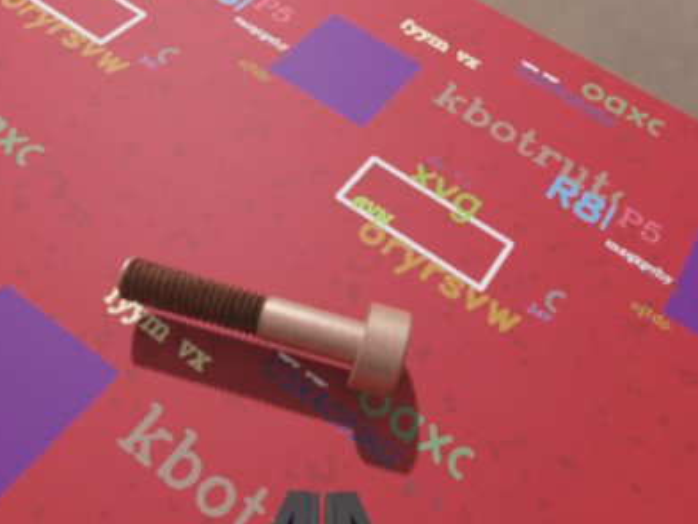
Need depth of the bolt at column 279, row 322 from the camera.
21.6 centimetres
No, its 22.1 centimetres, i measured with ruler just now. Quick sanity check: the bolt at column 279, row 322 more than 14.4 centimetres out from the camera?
yes
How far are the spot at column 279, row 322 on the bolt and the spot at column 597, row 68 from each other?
30.3 centimetres
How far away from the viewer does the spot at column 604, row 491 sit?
23.2 centimetres
